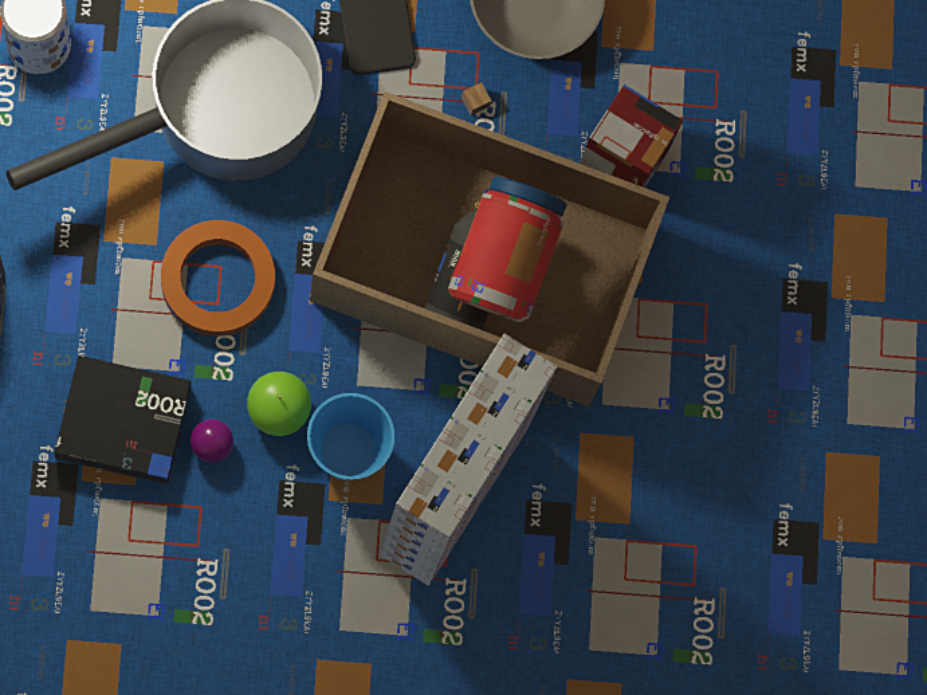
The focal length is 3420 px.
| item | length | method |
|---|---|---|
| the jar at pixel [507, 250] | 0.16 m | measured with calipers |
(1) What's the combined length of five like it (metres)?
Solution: 0.8
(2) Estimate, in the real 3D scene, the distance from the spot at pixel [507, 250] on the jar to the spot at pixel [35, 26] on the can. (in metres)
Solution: 0.65
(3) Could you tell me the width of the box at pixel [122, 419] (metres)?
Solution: 0.14
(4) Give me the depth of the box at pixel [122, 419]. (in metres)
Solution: 4.21
